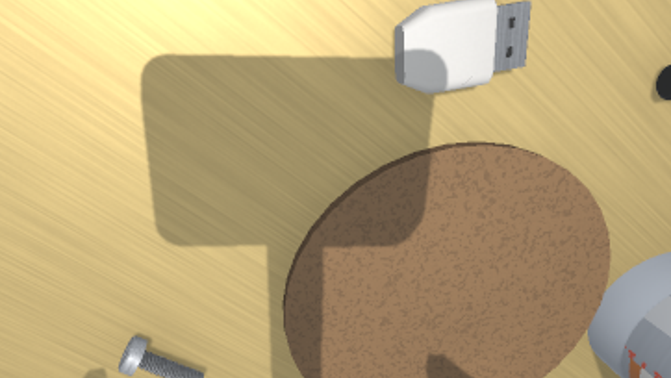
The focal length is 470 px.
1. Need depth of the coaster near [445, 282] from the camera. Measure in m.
0.145 m
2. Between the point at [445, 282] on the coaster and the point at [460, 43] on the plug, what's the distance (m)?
0.067 m
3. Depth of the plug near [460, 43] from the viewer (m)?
0.116 m
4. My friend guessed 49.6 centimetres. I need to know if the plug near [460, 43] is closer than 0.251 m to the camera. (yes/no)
yes
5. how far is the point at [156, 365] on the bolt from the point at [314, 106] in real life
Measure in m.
0.087 m
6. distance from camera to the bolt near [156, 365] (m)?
0.13 m
